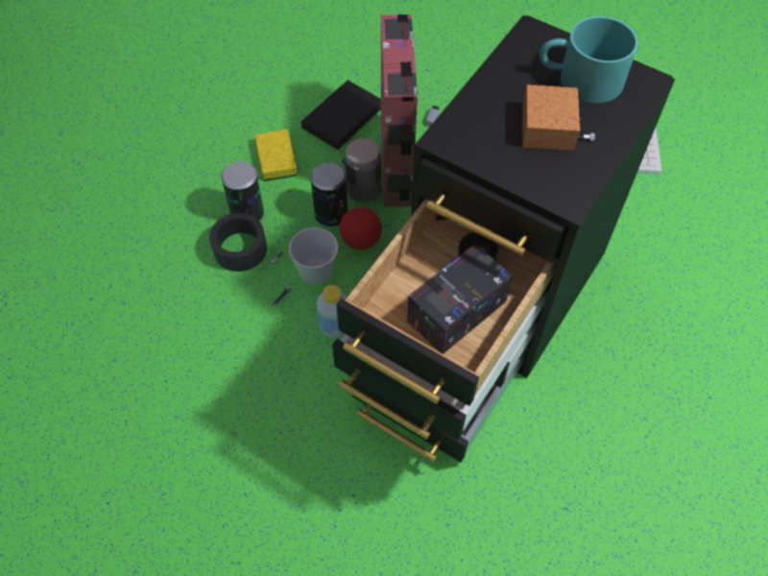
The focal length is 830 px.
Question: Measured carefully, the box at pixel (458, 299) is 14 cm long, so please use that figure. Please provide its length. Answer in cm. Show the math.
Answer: Real size = 14.0 cm (given)
There's nothing to calculate: the length is 14.0 cm.
